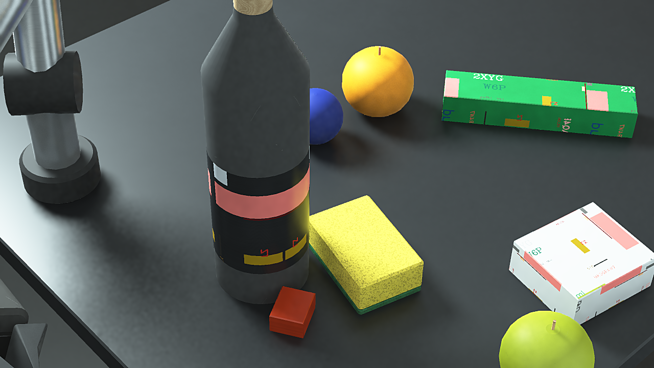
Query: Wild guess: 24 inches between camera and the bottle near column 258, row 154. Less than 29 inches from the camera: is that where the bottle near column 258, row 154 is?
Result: no
